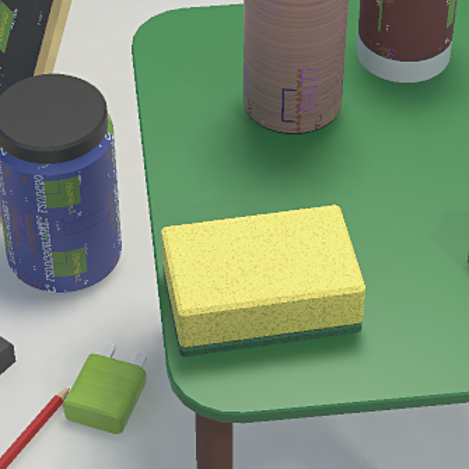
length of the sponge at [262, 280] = 3.5 in.
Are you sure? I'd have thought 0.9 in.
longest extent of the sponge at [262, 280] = 3.5 in.
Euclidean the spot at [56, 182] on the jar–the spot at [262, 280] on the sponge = 12.5 in.
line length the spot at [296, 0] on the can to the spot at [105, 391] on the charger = 13.4 in.
